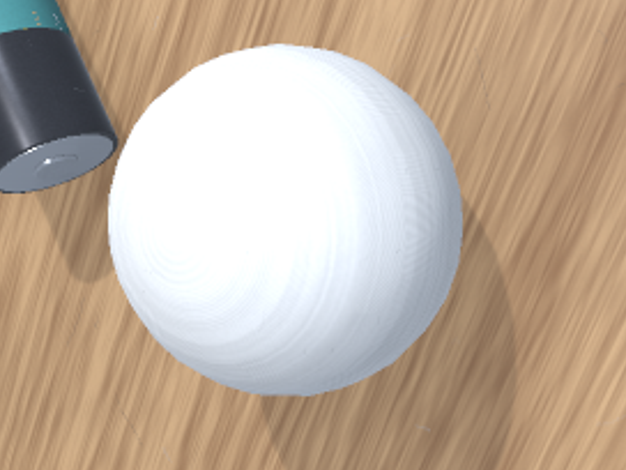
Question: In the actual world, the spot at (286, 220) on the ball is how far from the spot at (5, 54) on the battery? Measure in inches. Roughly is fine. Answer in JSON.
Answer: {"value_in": 4}

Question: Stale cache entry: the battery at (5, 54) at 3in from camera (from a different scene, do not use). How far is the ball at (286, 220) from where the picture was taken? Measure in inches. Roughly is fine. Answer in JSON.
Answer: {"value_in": 7}

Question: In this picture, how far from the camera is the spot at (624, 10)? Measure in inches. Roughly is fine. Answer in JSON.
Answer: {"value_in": 8}

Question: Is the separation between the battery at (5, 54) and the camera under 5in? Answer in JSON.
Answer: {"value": false}

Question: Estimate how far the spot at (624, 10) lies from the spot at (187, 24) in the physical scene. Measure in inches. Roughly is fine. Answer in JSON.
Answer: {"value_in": 4}

